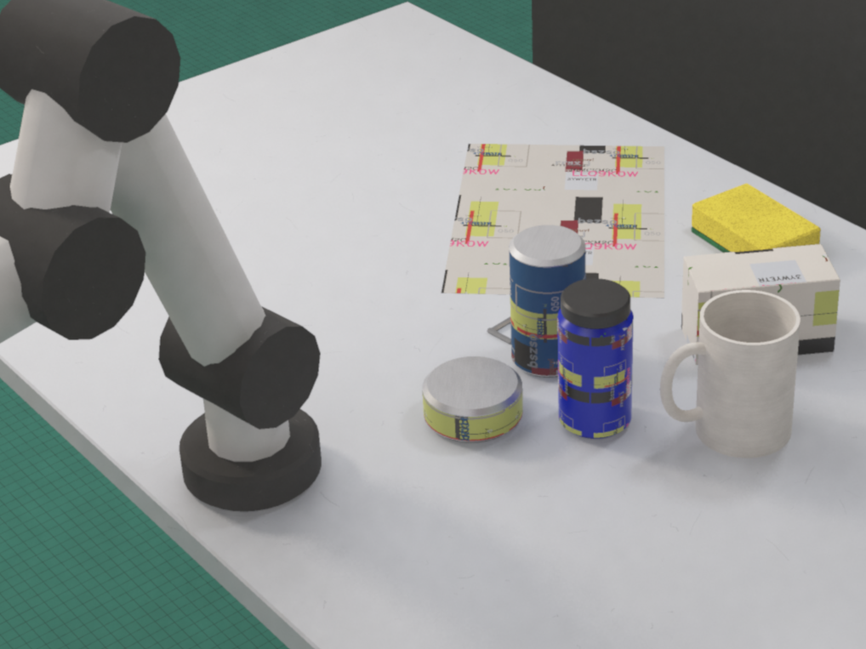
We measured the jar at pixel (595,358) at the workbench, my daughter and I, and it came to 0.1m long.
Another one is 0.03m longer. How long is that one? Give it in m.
0.13m
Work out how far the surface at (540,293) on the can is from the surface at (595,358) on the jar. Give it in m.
0.08m
